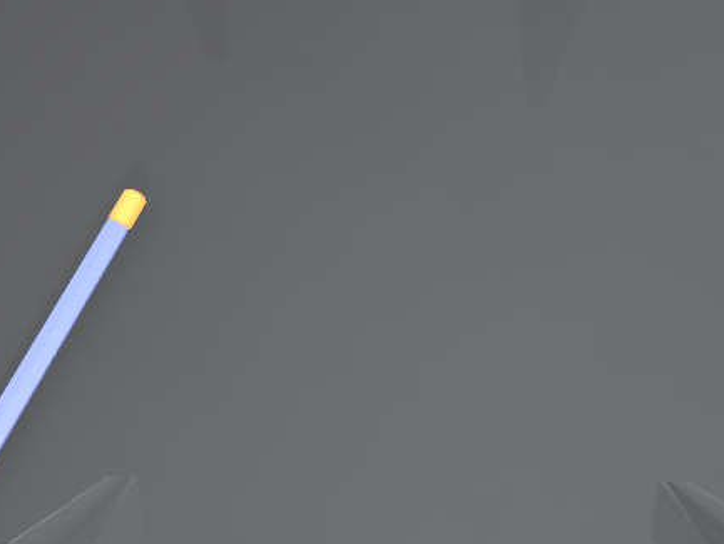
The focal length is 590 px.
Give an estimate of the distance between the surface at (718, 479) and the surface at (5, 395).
19 centimetres
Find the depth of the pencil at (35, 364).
17 centimetres
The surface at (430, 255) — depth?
17 centimetres
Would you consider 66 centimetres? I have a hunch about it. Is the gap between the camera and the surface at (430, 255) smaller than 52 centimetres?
yes
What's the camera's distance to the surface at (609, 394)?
15 centimetres
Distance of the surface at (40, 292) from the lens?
18 centimetres
